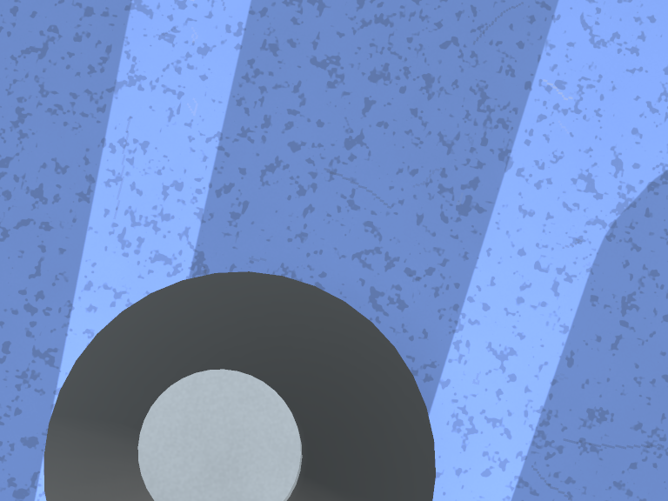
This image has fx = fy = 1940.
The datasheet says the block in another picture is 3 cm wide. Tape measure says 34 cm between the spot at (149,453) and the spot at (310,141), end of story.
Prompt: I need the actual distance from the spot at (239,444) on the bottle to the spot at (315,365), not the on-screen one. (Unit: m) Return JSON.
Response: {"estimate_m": 0.051}

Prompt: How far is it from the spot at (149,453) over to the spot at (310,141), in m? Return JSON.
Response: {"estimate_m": 0.34}

